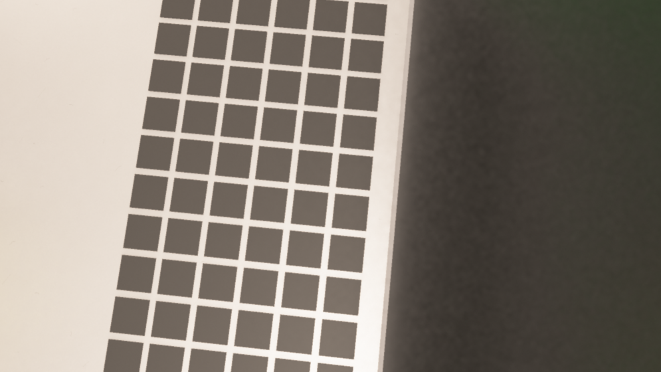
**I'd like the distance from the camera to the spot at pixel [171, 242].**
302 mm

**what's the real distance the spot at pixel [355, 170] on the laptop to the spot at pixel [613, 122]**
166 mm

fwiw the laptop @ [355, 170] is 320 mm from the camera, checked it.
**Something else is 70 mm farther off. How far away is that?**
390 mm

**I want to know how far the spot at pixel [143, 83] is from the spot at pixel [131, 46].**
21 mm

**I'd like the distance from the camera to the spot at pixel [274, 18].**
335 mm

